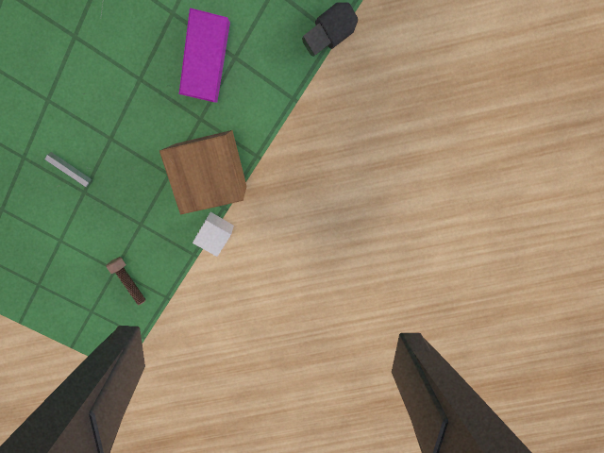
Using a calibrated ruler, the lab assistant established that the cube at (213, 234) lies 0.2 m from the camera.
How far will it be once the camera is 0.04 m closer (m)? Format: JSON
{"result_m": 0.16}
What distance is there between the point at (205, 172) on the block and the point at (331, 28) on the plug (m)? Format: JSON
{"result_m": 0.094}
